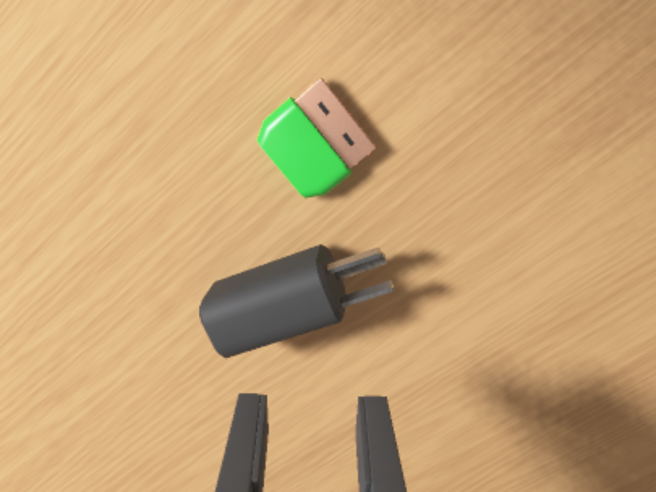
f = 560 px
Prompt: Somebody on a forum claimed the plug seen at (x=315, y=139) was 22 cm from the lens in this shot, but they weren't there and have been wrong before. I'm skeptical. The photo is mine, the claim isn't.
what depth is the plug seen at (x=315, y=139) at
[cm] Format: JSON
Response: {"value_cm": 18.4}

